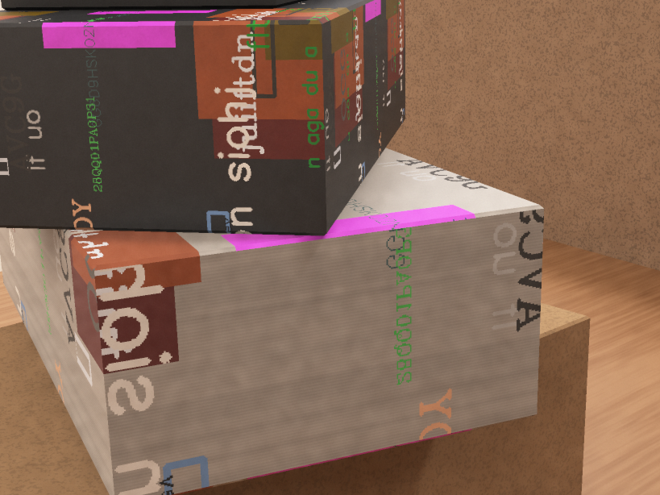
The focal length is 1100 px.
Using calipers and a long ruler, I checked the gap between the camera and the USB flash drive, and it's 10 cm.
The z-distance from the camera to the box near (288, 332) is 23 cm.
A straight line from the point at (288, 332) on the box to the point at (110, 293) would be 4 cm long.
